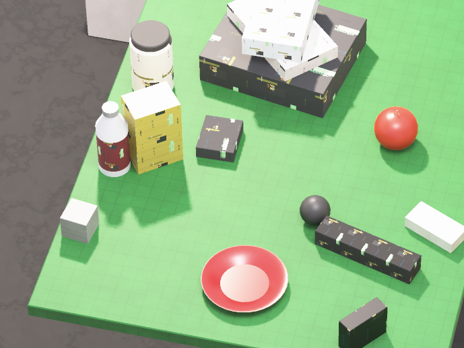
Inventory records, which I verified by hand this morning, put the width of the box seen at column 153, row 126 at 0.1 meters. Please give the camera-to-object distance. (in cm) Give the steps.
Real span = 10.0 cm (your figure)
Edge pixels: (128, 131), (181, 122)
Span in pixels = √((181 - 128)² + (131 - 122)²) = 54 px
Focal length ≈ 2600 px
Depth = focal length × real span / span in pixels = 2600 × 10.0 / 54 = 481.5 cm
